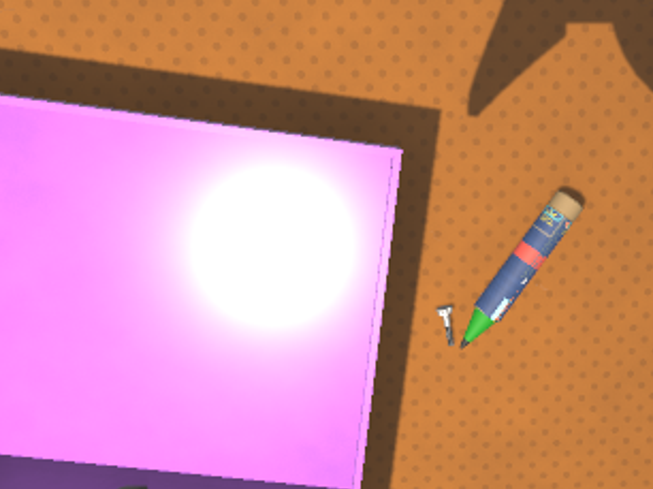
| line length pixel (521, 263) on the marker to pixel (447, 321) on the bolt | 5.8 centimeters |
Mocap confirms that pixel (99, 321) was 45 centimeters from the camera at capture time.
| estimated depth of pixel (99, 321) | 45 centimeters |
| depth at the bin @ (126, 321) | 44.8 centimeters |
